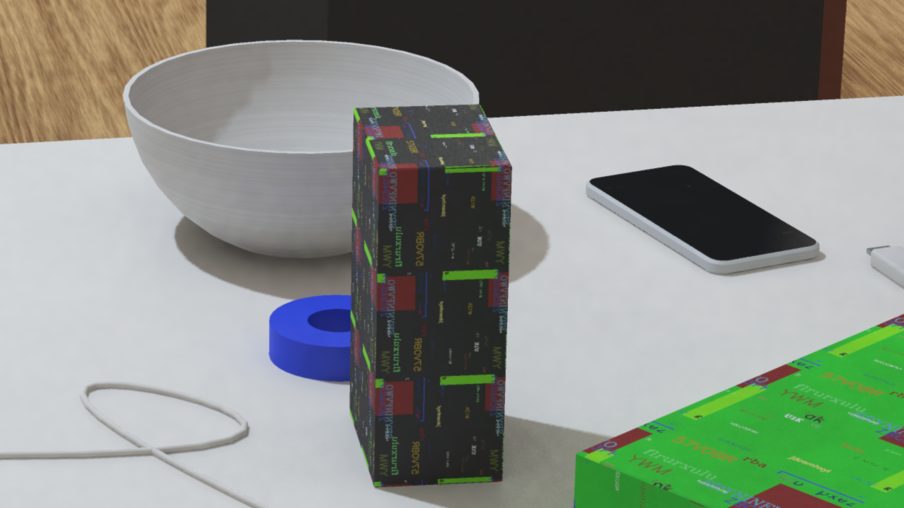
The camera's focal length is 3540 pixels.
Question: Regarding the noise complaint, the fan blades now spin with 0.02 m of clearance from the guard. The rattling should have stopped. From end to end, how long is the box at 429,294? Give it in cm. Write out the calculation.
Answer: Distance ≈ 168.9 cm
Edges: (428, 484), (433, 105)
Span in pixels = √((433 − 428)² + (484 − 105)²) = 379 px
Actual span = distance × span in pixels ÷ focal length = 168.9 × 379 ÷ 3540 = 18.1 cm
